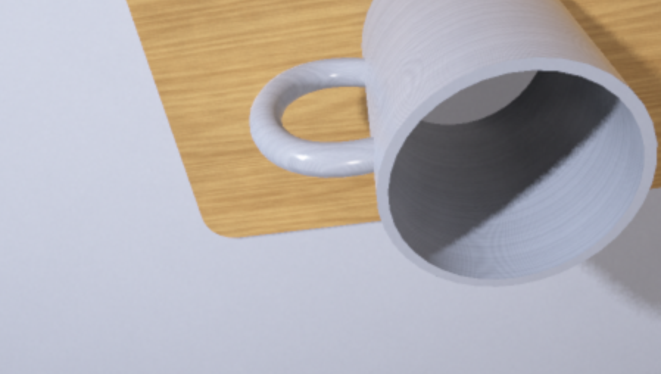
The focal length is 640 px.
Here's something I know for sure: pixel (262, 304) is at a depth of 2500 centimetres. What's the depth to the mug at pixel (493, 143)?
23.9 centimetres

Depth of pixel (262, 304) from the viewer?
About 32.2 centimetres, going by the photo. Is 2500 centimetres a typo?

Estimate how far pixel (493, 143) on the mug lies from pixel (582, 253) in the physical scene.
7.1 centimetres

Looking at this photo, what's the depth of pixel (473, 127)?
25.2 centimetres

